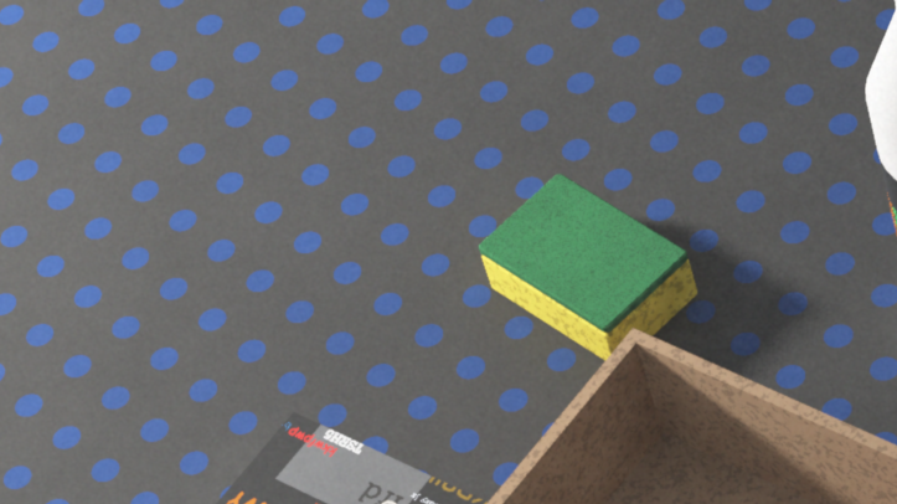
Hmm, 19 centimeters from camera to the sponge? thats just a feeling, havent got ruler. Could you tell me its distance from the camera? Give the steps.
Physical size ≈ 10.0 cm
Edge pixels: (508, 217), (668, 320)
Apparent size = √((668 − 508)² + (320 − 217)²) = 190 px
Focal length ≈ 4650 px
Distance from the camera = focal length × physical size ÷ apparent size = 4650 × 10.0 ÷ 190 = 244.7 cm
